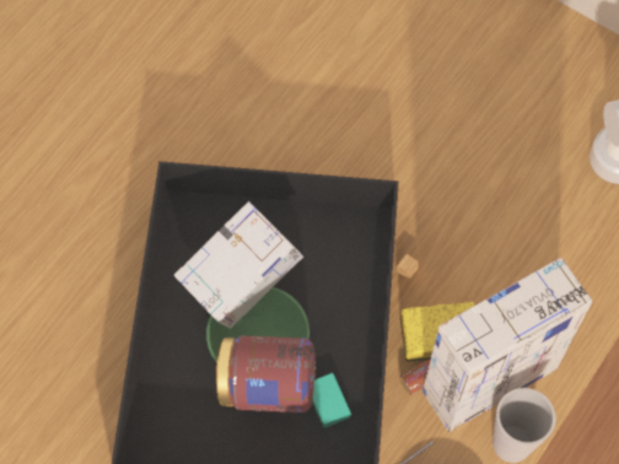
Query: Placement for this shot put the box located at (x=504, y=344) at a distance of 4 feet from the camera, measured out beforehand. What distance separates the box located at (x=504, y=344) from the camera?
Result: 4 feet
